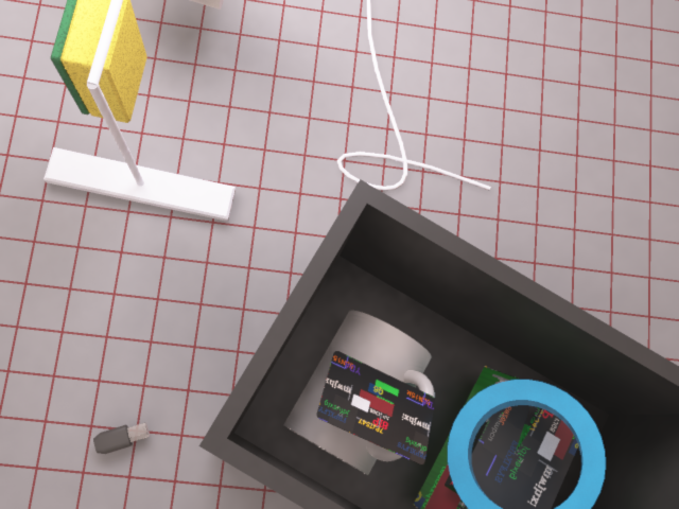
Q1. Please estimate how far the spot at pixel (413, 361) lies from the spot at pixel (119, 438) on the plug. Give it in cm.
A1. roughly 24.4 cm

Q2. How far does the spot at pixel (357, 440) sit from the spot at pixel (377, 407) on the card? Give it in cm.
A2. roughly 4.6 cm

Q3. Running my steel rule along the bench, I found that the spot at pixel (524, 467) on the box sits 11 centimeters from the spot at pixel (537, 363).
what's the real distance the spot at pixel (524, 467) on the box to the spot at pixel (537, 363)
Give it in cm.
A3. 11 cm

